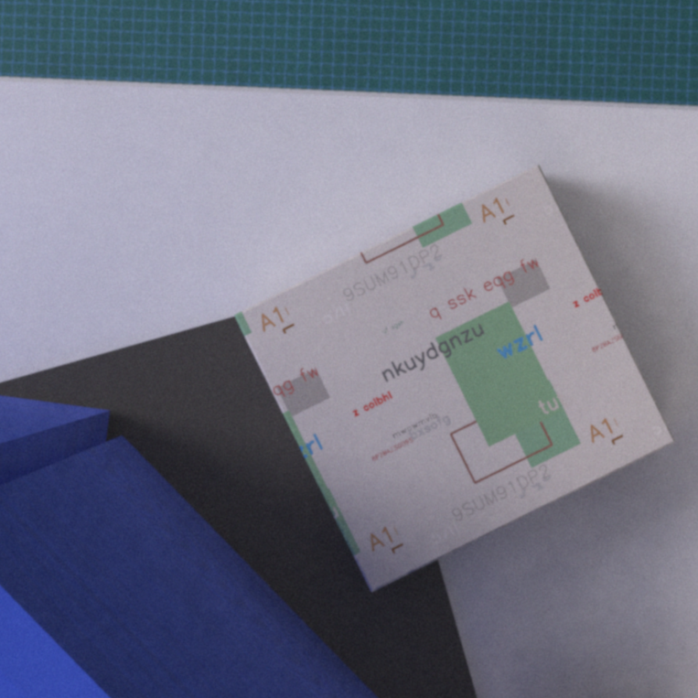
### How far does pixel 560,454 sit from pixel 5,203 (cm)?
23.3 cm

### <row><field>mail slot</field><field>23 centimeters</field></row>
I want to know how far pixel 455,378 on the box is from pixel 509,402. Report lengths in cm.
2.2 cm

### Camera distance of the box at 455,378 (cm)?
61.1 cm

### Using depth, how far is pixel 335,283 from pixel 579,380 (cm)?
9.6 cm

